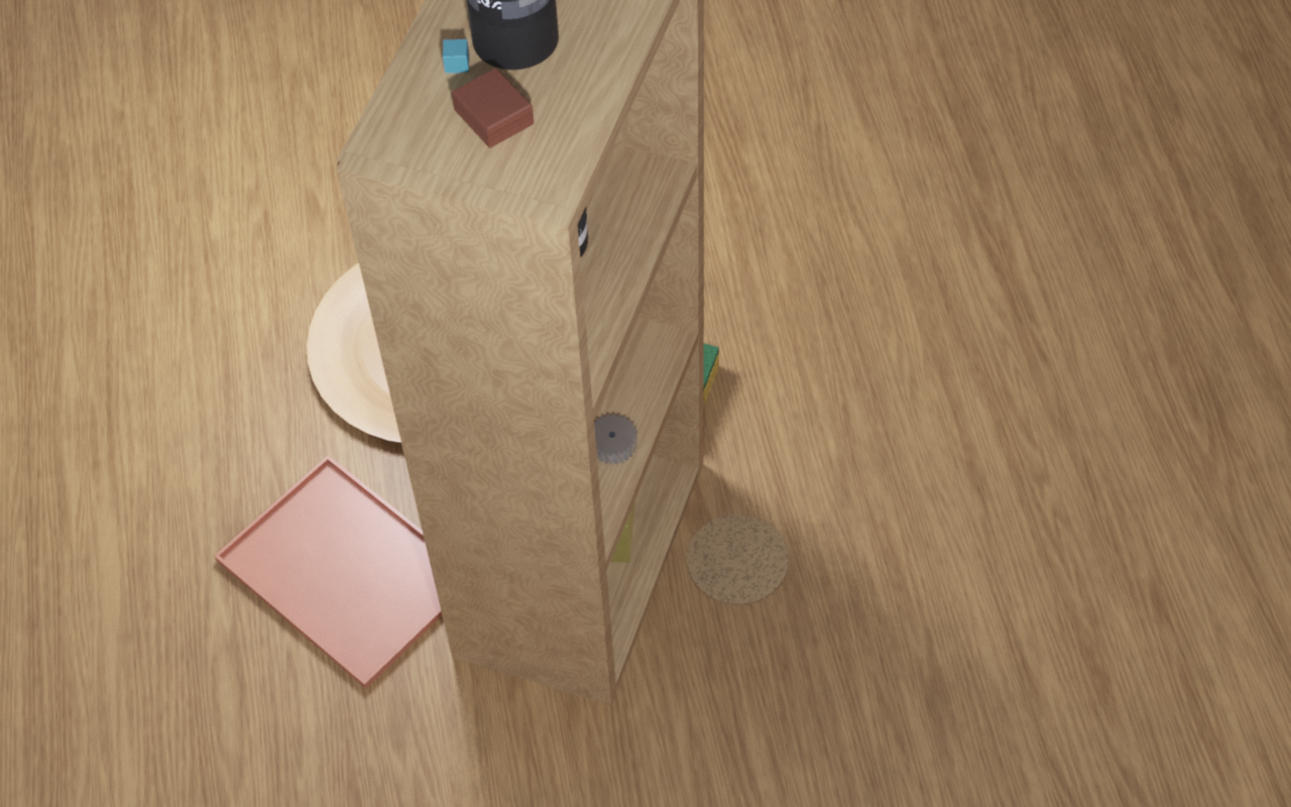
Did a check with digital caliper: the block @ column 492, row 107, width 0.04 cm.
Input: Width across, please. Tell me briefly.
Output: I think there's been a mix-up: it looks like 0.04 meters, not 0.04 cm.
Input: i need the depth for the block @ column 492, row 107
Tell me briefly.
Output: Looks like 1.29 meters.
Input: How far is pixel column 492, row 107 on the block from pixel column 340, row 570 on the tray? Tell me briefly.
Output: Approximately 0.77 meters.
